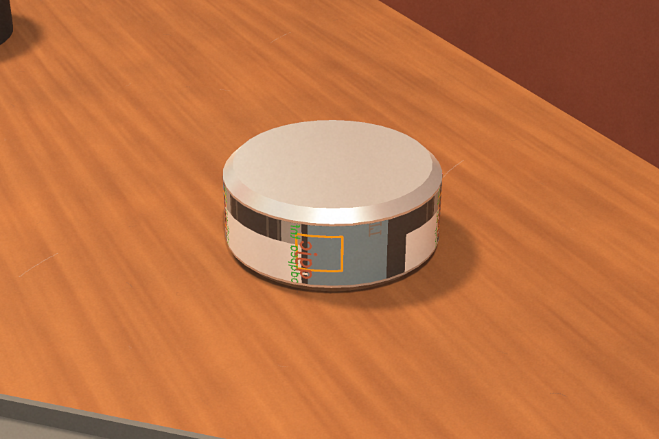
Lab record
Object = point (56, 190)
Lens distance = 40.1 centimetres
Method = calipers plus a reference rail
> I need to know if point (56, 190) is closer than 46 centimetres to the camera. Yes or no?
Yes.
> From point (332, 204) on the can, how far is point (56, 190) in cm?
Around 11.6 centimetres.
